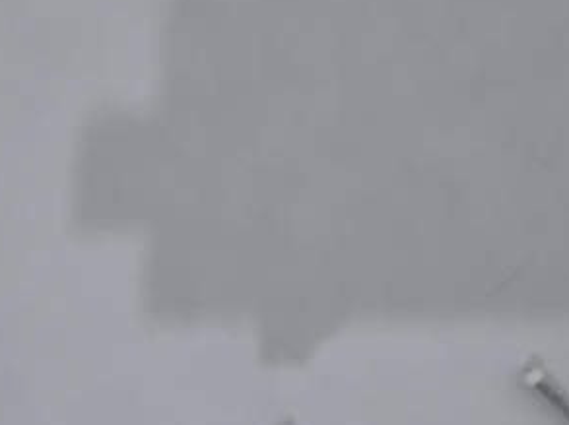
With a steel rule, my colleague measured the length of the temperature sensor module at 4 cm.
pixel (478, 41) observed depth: 22.6 cm
